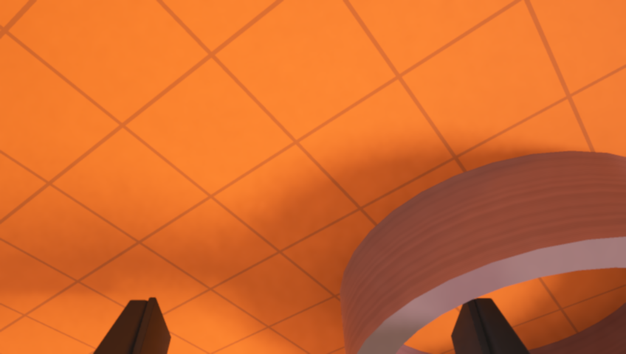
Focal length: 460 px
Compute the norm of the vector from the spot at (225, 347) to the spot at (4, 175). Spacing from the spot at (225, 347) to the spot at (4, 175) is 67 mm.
67 mm
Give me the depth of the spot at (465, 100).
74 mm
